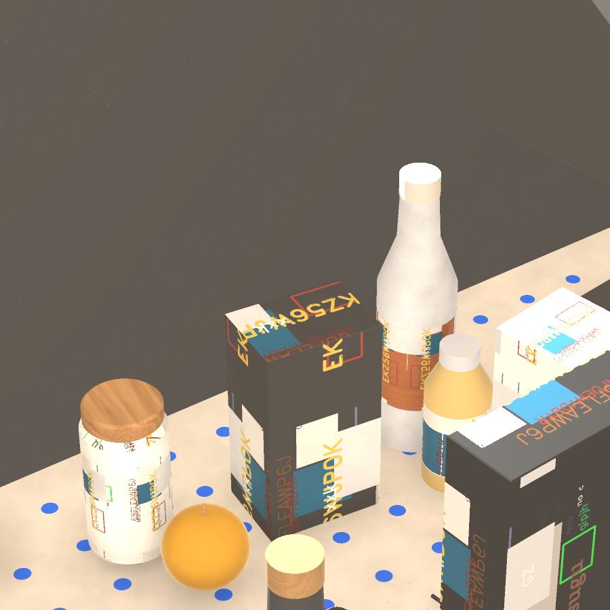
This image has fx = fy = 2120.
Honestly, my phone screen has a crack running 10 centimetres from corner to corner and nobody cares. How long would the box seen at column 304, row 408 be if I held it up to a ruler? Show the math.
Distance from the camera ≈ 152.4 cm
Opposite edges: (302, 290), (310, 527)
Apparent size = √((310 − 302)² + (527 − 290)²) = 237 px
Real size = distance from the camera × apparent size ÷ focal length = 152.4 × 237 ÷ 2120 = 17.0 cm
